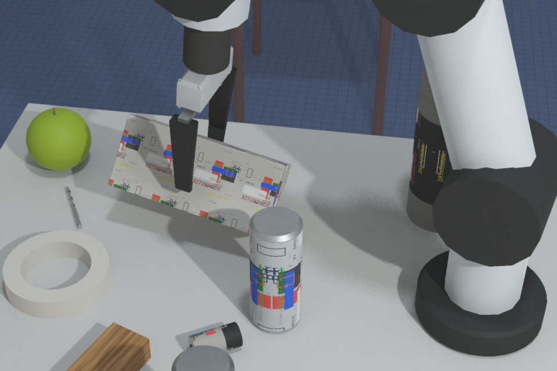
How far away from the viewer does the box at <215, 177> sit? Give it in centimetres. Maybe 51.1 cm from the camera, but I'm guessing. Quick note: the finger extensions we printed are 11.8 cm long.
112.1
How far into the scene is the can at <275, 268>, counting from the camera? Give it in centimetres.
99.7
